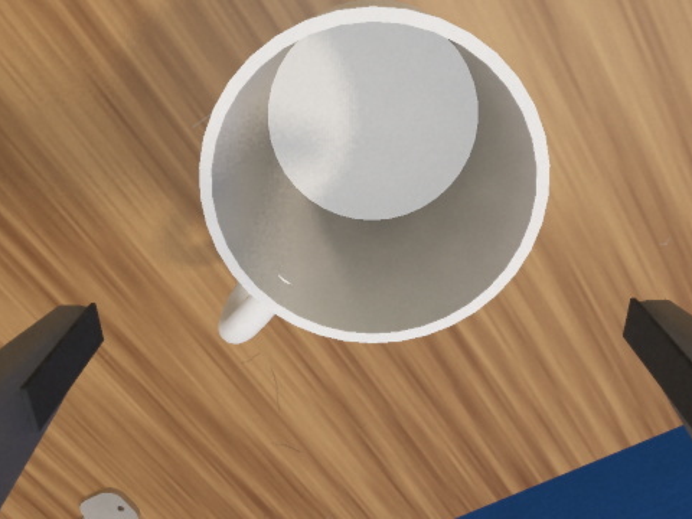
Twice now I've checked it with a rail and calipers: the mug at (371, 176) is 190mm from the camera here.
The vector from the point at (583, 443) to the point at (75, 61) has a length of 230mm.
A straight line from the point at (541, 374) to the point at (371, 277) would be 101mm long.
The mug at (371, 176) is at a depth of 190mm.
